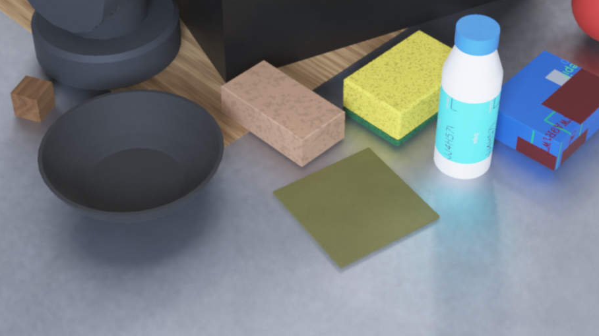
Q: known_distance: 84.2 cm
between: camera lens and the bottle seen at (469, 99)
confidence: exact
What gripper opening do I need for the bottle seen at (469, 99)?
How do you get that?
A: Distance from the camera ≈ 84.2 cm (as stated)
Edges: (440, 92), (499, 100)
Size in the image = √((499 - 440)² + (100 - 92)²) = 60 px
Focal length ≈ 1200 px
Actual size = distance from the camera · size in the image / focal length = 84.2 · 60 / 1200 = 4.2 cm
